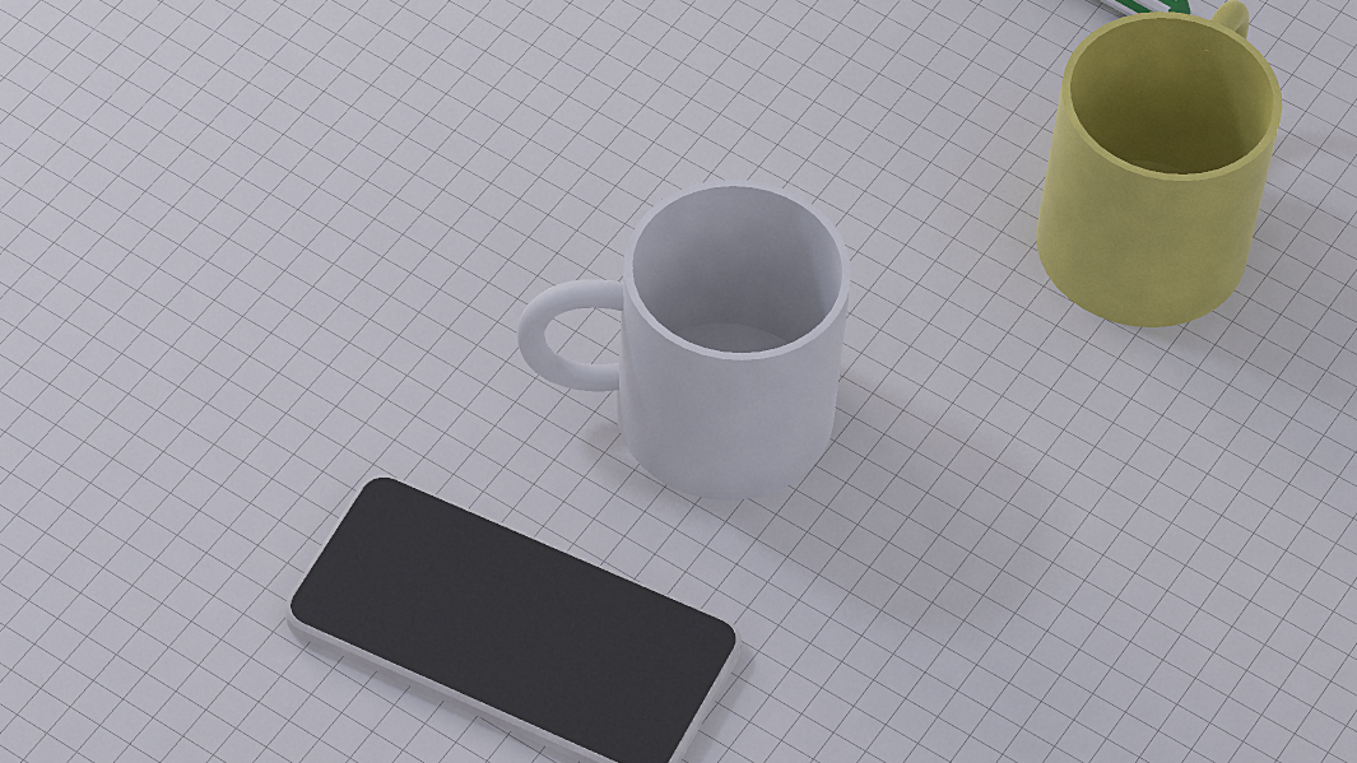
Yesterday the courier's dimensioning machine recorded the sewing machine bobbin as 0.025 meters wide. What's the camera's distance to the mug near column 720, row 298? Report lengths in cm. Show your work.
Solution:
Physical size ≈ 10.1 cm
Edge pixels: (627, 246), (831, 427)
Apparent size = √((831 − 627)² + (427 − 246)²) = 273 px
Focal length ≈ 4430 px
Distance from the camera = focal length × physical size ÷ apparent size = 4430 × 10.1 ÷ 273 = 163.9 cm
